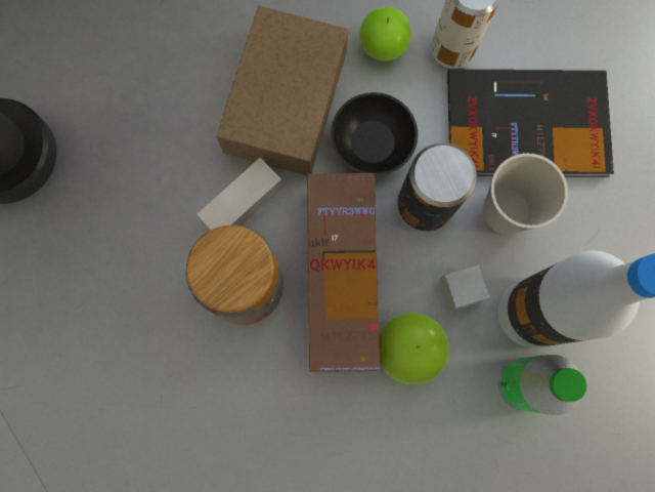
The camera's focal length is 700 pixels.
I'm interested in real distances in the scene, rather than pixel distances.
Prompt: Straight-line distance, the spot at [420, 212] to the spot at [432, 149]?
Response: 0.072 m or so.

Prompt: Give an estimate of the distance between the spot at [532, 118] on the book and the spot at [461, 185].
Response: Somewhere around 0.19 m.

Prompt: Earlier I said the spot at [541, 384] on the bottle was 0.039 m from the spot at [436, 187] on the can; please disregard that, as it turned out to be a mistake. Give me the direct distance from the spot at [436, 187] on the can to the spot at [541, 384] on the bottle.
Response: Approximately 0.212 m.

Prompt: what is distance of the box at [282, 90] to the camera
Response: 0.775 m from the camera.

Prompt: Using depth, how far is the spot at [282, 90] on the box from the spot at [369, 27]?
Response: Roughly 0.127 m.

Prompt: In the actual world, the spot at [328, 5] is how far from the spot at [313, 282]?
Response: They're about 0.357 m apart.

